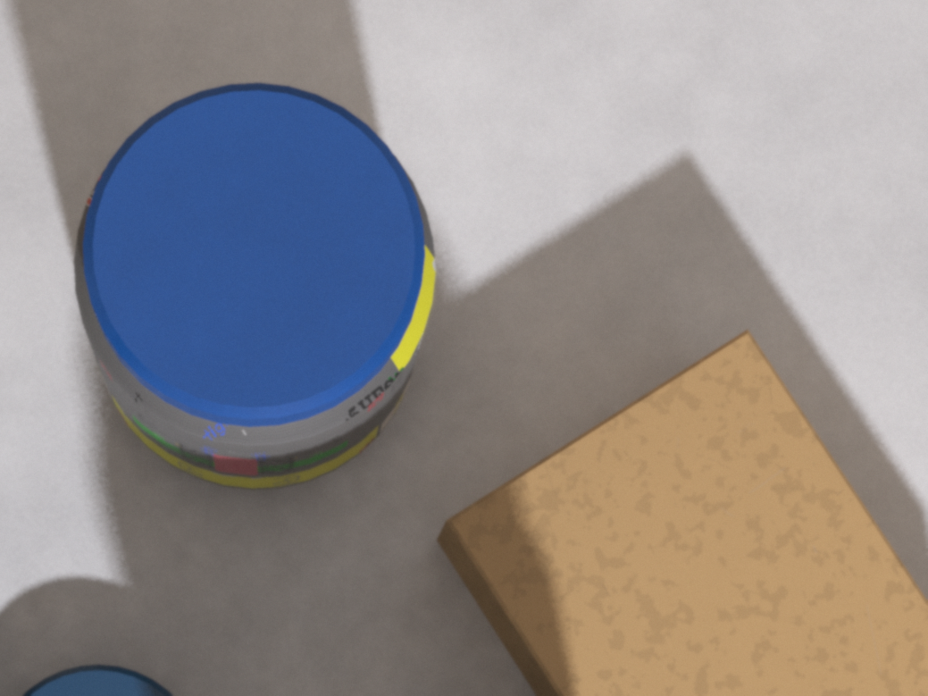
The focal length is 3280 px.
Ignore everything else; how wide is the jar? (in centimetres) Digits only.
7.1
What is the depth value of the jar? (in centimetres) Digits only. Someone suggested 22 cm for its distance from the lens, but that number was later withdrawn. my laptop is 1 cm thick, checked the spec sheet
62.2
